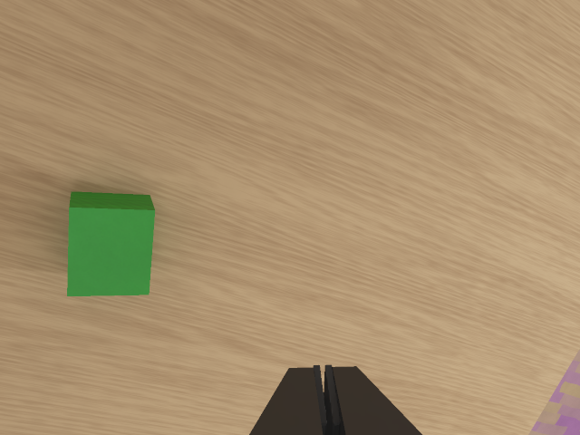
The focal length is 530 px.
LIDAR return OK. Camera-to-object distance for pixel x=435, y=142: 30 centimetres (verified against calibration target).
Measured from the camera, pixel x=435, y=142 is 30 centimetres away.
